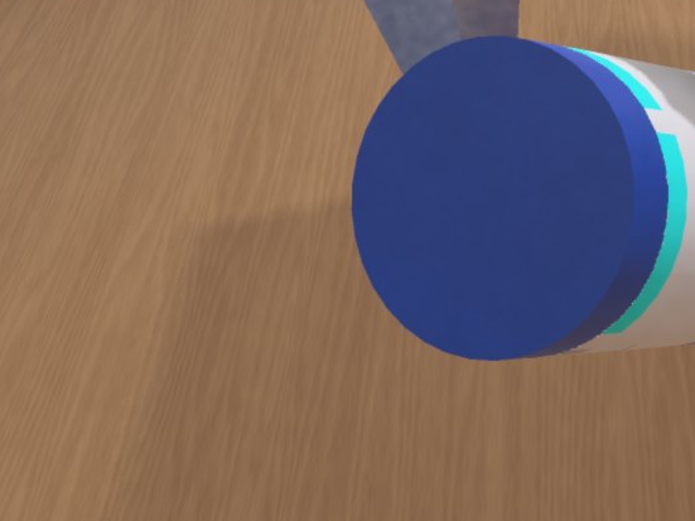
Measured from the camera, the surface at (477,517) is 80 in away.
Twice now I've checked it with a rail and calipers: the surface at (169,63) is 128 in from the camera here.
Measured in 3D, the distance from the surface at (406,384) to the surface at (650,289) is 75 in.
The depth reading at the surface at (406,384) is 89 in.
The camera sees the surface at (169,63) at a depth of 128 in.
